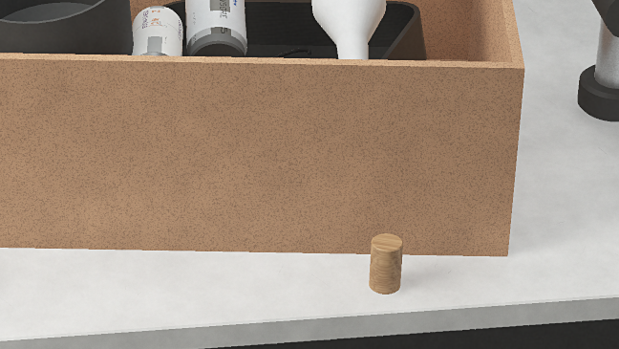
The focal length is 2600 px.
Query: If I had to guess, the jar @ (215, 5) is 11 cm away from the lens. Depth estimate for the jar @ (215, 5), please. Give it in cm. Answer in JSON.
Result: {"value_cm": 270}
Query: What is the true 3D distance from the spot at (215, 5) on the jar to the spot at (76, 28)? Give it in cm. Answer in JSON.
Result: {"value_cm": 22}
